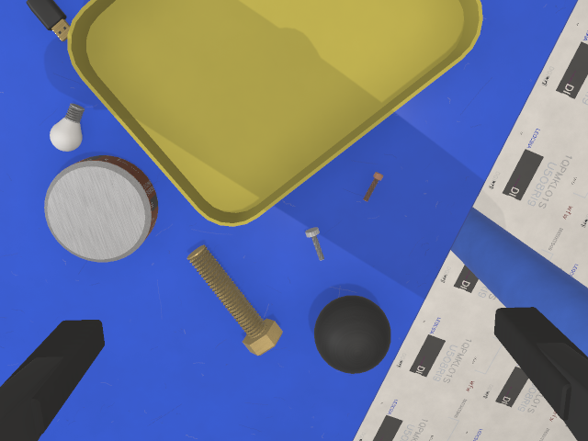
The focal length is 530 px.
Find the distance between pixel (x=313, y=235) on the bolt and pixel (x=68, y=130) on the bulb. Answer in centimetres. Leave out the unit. 21.7
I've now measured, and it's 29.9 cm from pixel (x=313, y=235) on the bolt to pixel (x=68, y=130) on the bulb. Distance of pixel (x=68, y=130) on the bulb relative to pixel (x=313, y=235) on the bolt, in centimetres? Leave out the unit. 29.9
